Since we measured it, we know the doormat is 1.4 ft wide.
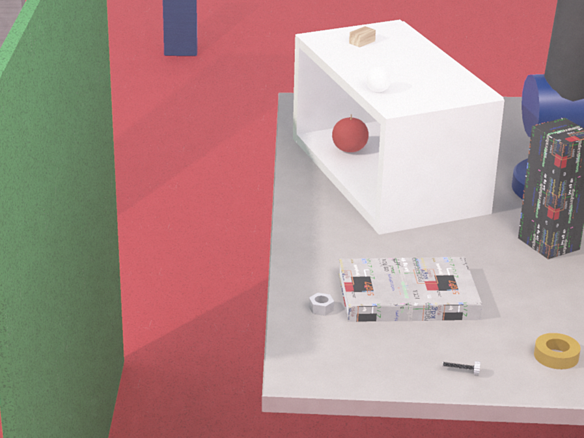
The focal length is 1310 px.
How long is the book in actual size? 0.6 ft end to end.
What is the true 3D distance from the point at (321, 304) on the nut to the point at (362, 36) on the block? Estimated: 1.9 ft.
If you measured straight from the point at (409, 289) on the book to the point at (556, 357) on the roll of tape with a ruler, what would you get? Just about 0.8 ft.
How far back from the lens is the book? 6.3 ft or so.
